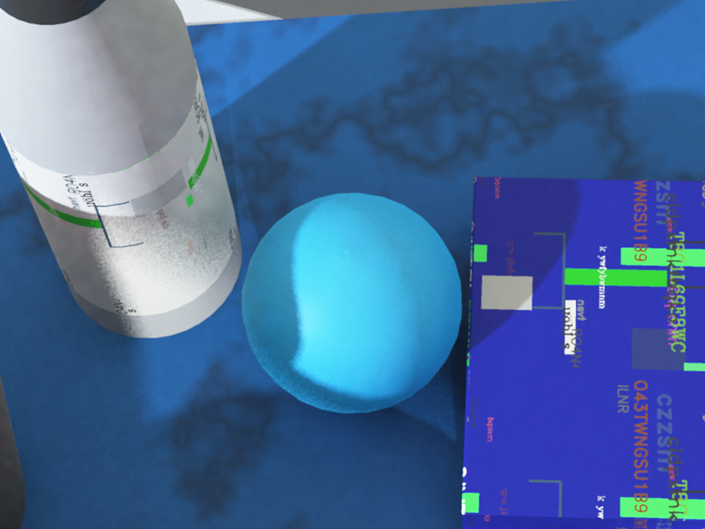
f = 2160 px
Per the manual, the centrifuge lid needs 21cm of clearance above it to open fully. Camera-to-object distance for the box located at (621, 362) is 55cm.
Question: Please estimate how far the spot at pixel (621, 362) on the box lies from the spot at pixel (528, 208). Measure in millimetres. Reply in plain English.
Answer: Straight line: 50 millimeters.

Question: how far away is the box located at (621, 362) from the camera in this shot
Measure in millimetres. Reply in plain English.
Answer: 550 millimeters.

